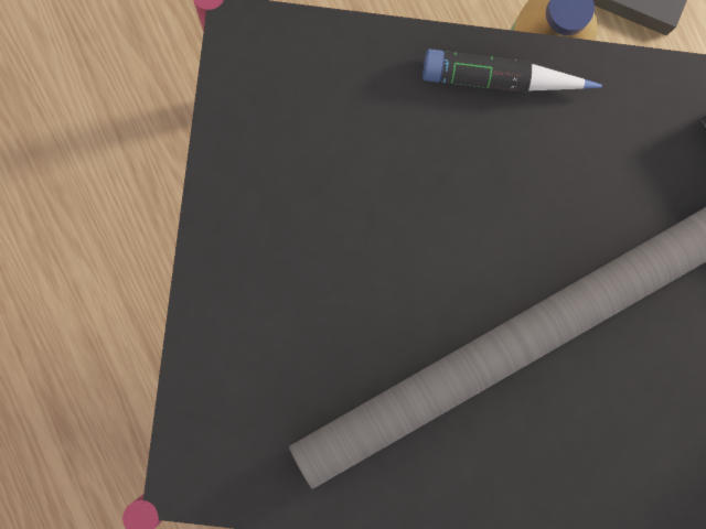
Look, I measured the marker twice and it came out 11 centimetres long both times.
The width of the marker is 1.8 centimetres.
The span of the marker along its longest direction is 11 centimetres.
